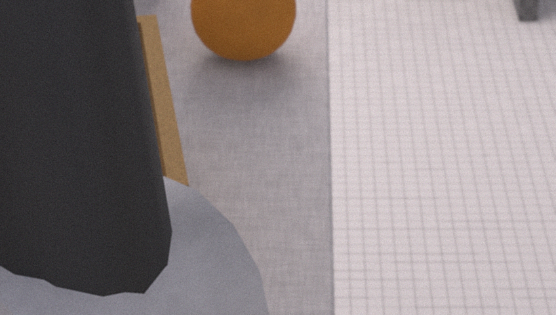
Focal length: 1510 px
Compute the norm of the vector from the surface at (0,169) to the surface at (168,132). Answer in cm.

29.5 cm

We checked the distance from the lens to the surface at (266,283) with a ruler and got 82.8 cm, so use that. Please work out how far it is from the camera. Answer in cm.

82.8 cm

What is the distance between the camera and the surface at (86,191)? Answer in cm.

49.6 cm

